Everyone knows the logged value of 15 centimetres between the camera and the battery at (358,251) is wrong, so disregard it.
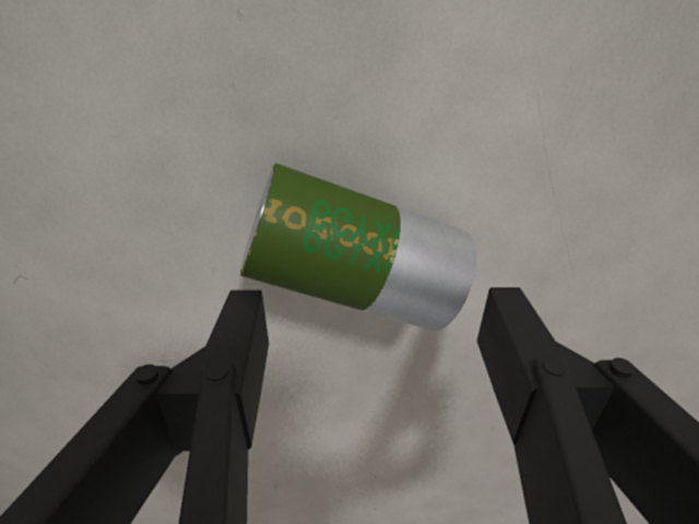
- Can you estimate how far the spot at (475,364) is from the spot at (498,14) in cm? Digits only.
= 13.4
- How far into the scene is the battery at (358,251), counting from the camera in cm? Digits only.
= 11.8
